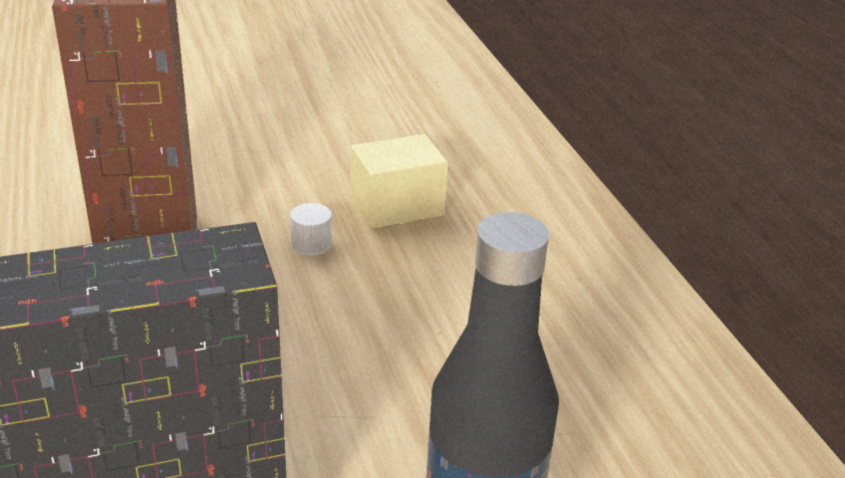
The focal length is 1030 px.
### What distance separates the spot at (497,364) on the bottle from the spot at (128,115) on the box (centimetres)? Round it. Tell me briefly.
Around 37 centimetres, point to point.

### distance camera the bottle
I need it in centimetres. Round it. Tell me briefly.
45 centimetres from the camera.

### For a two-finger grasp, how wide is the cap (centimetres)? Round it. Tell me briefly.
3 centimetres, roughly.

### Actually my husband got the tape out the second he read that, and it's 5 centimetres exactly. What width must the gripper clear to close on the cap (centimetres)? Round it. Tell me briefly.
5 centimetres wide.

